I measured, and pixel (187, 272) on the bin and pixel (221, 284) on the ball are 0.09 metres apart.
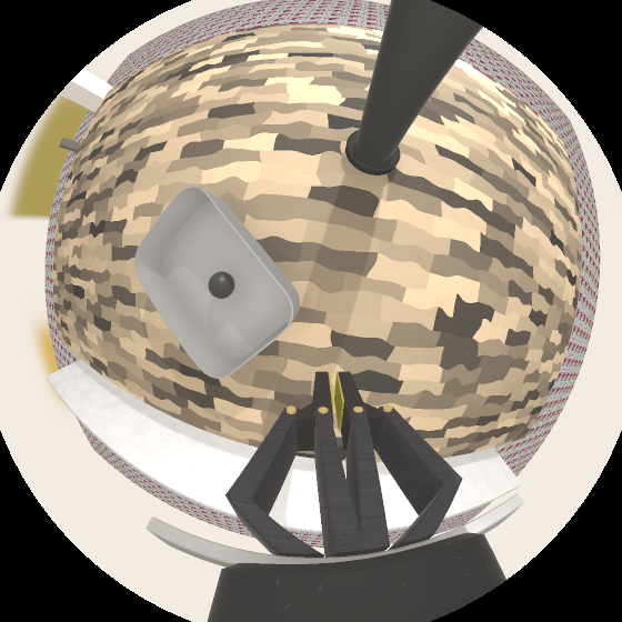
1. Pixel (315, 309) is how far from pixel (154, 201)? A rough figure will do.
0.34 metres
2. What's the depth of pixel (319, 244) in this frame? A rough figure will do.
0.26 metres
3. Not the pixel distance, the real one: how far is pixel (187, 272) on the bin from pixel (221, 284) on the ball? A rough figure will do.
0.09 metres
